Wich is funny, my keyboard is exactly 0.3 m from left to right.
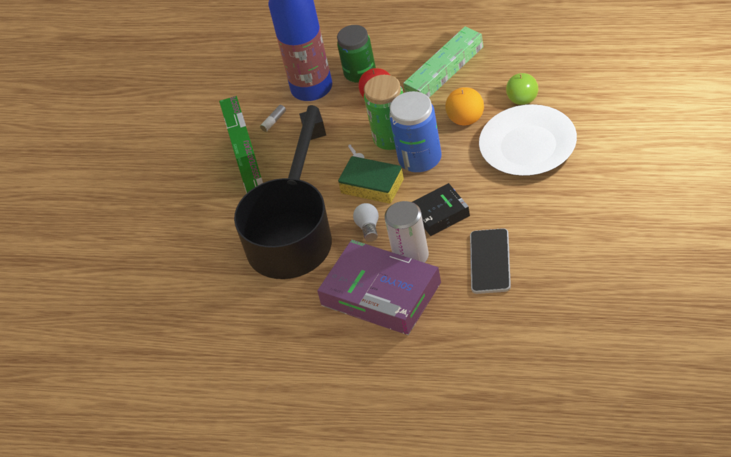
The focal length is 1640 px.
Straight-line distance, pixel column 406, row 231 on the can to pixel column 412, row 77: 0.47 m.
